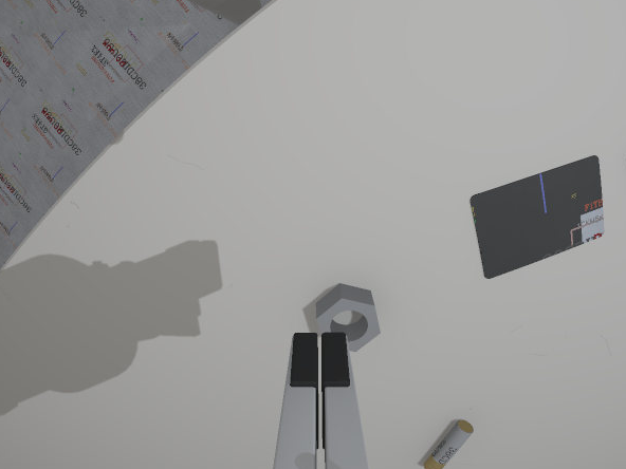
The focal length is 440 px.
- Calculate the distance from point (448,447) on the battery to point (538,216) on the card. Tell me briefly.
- From point (448,447) on the battery to point (538,216) on the card it is 17.7 centimetres.
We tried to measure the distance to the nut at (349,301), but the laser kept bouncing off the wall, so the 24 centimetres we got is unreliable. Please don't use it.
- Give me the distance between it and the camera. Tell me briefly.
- Along the camera's viewing axis, the nut at (349,301) is 23.2 centimetres out.
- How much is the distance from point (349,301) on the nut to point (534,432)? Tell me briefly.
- A straight line from point (349,301) on the nut to point (534,432) would be 21.5 centimetres long.
